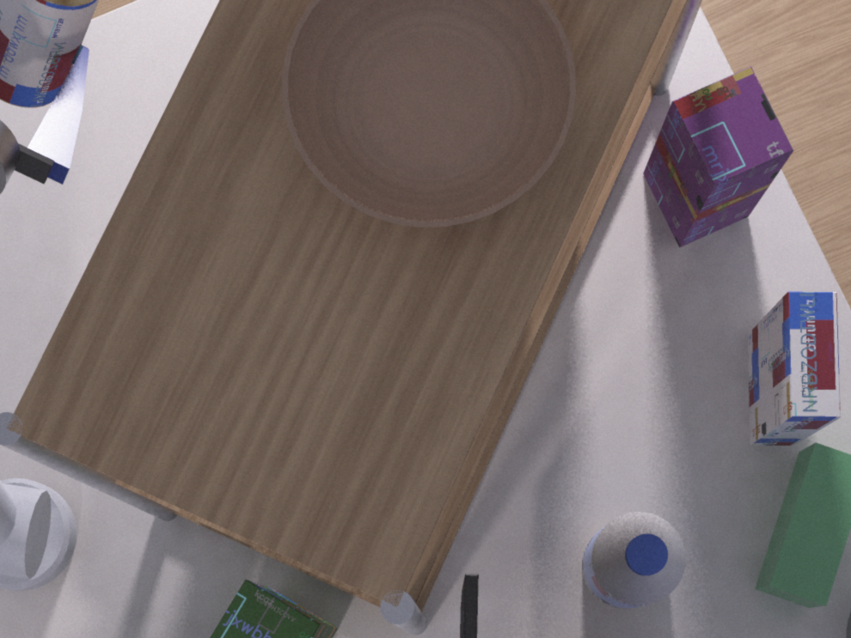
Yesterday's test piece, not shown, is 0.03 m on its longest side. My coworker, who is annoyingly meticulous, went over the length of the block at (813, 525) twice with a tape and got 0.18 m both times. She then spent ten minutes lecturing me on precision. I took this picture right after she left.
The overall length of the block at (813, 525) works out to 0.18 m.
